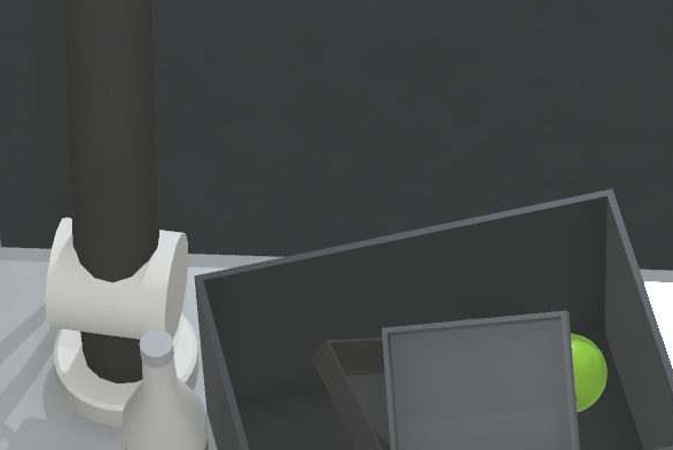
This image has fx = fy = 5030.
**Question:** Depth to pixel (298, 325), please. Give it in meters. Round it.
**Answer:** Its depth is about 4.7 meters.

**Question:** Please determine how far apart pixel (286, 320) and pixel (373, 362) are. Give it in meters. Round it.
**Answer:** 0.1 meters or so.

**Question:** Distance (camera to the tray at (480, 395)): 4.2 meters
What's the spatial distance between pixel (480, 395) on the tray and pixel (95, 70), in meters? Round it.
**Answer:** I get 0.4 meters.

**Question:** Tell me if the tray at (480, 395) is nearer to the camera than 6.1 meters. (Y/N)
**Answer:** Y

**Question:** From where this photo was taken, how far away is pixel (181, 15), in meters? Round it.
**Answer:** Depth: 4.5 meters.

